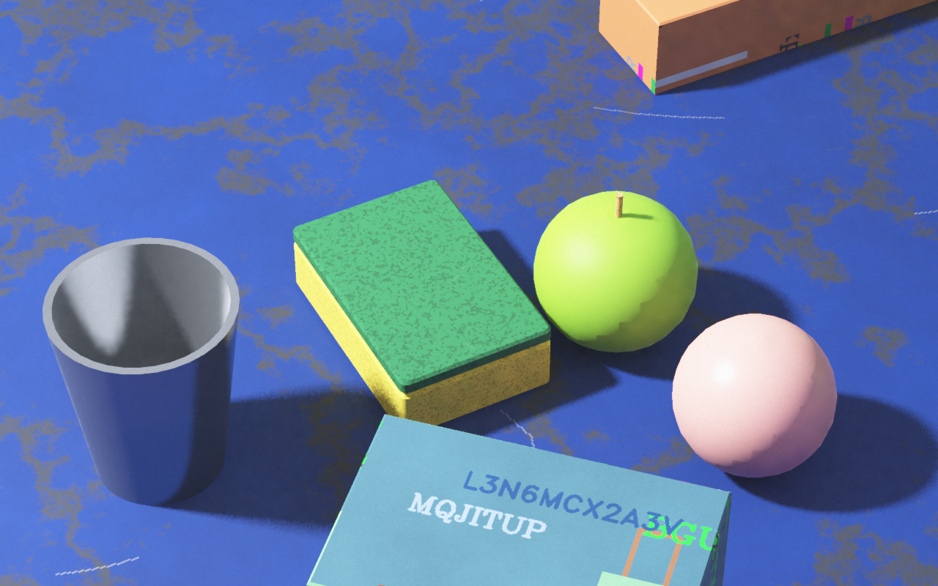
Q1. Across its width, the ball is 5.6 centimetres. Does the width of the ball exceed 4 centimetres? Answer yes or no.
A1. Yes

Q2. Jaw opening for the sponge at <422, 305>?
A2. 6.6 centimetres

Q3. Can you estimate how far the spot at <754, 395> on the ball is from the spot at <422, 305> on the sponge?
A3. 13.2 centimetres

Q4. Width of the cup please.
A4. 5.9 centimetres

